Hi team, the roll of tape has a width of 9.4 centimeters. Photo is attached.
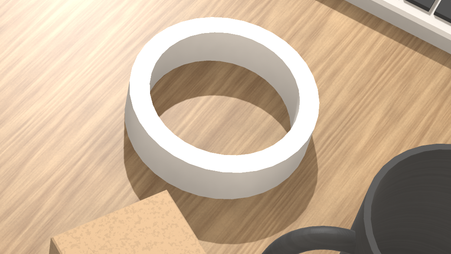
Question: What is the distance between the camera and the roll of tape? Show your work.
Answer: Real size ≈ 9.4 cm, as given
Edges: (130, 78), (310, 138)
Apparent size = √((310 − 130)² + (138 − 78)²) = 190 px
Focal length ≈ 1380 px
Depth = focal length × real size ÷ apparent size = 1380 × 9.4 ÷ 190 = 68.3 cm
